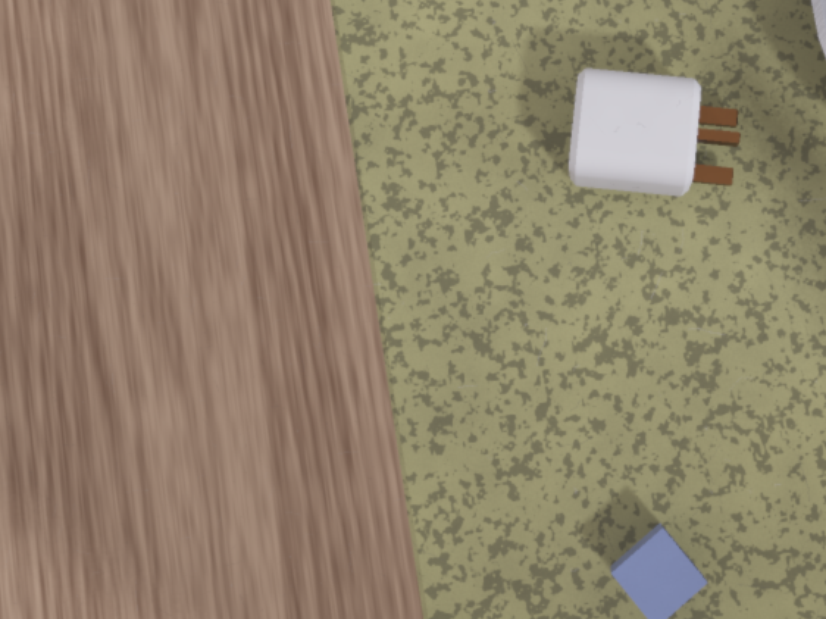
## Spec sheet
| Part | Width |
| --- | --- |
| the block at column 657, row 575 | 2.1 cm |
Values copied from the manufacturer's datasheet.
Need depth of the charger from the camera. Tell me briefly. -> 46.3 cm from the camera.
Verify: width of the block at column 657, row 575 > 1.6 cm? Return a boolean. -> true
